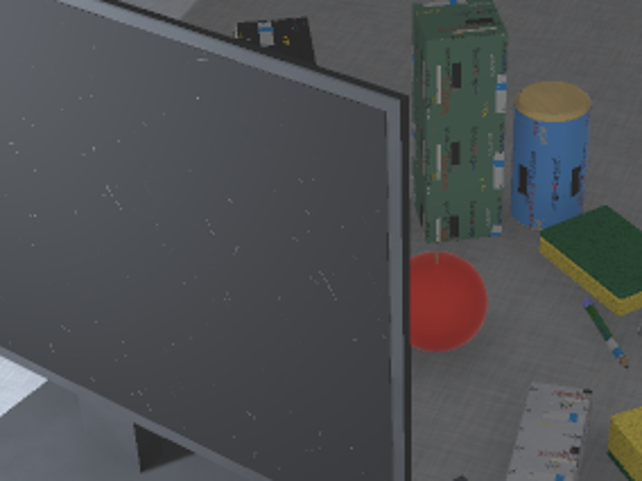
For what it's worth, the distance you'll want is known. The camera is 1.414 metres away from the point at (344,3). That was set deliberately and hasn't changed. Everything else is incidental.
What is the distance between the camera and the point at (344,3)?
1.414 metres
